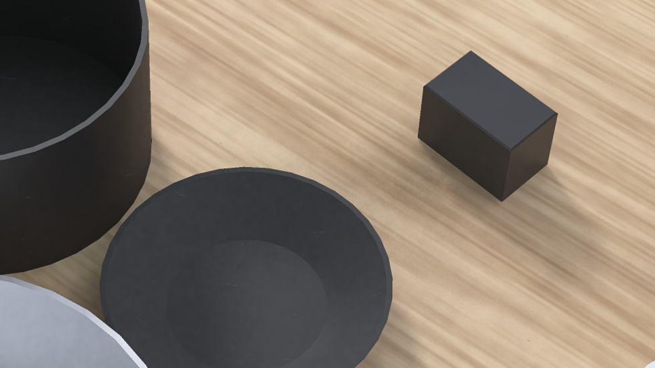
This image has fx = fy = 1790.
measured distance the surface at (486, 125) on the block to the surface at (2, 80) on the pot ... 27 cm
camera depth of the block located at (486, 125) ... 92.4 cm
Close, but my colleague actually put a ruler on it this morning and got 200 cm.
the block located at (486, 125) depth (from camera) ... 200 cm
